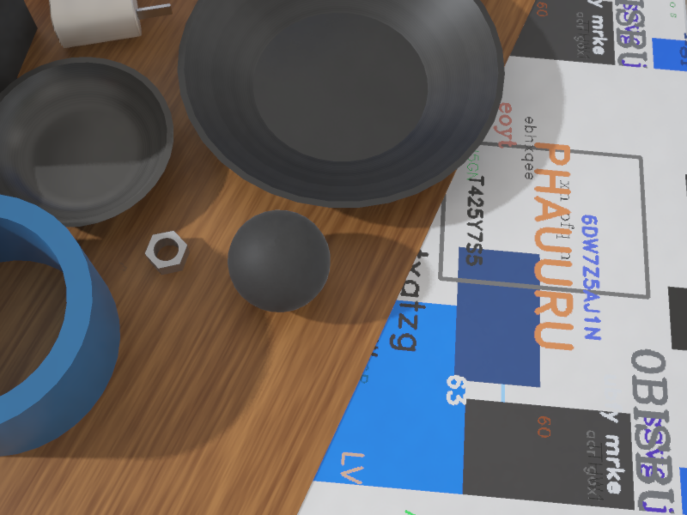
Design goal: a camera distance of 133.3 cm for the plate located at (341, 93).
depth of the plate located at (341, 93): 40.1 cm
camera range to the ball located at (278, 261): 32.8 cm
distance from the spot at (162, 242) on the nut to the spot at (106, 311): 4.7 cm
